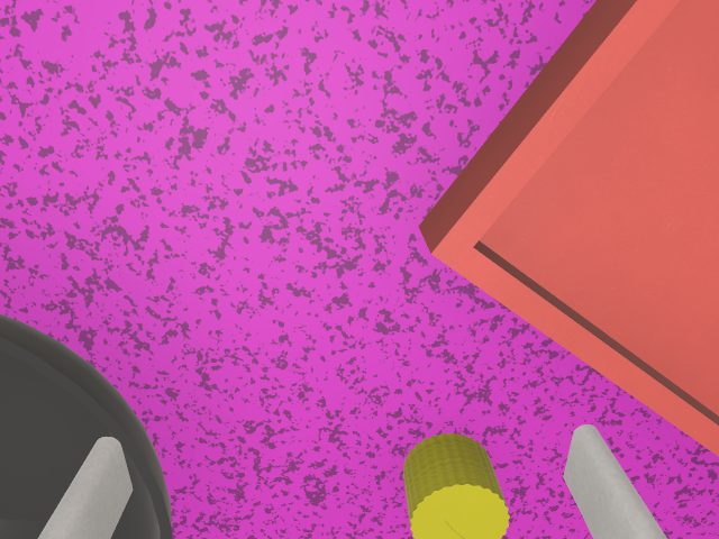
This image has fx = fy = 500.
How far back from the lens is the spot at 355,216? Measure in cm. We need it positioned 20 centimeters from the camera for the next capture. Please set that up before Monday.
14.1 cm.

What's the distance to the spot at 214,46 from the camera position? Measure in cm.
12.5 cm from the camera.

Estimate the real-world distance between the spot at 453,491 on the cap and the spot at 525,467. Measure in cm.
My estimate is 4 cm.

